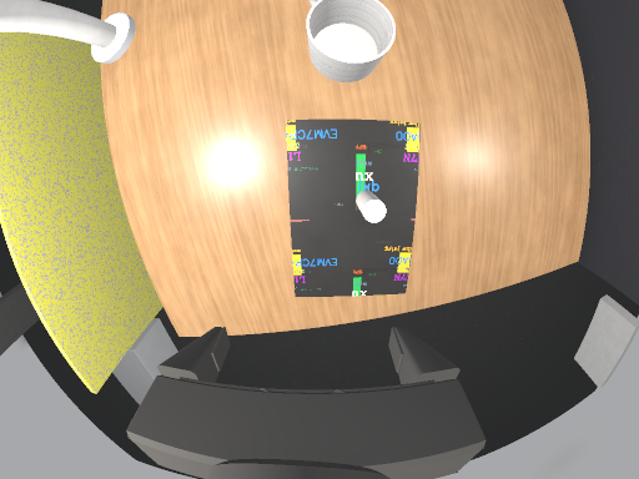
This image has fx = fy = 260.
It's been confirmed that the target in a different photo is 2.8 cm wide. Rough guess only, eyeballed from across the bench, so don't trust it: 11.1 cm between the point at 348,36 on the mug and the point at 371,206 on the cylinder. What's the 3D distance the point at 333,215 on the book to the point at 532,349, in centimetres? roughly 233.8 cm
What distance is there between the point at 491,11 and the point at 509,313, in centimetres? That's roughly 173.2 cm.
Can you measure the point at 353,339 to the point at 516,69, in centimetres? The distance is about 140.8 cm.
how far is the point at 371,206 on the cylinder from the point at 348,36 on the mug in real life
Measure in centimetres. Roughly 22.3 cm.
